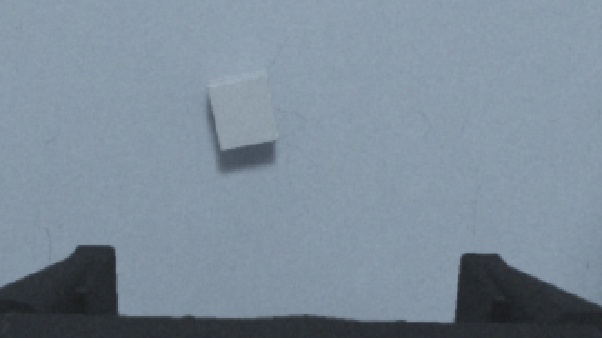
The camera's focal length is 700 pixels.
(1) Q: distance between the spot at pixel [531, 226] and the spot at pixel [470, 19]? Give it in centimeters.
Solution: 9.9
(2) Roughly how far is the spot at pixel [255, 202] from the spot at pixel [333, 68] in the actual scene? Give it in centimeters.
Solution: 6.7
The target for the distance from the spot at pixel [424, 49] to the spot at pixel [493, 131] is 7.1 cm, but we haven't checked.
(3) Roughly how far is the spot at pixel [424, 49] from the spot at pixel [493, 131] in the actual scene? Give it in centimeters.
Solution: 4.8
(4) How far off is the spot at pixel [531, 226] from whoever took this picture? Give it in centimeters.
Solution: 32.4
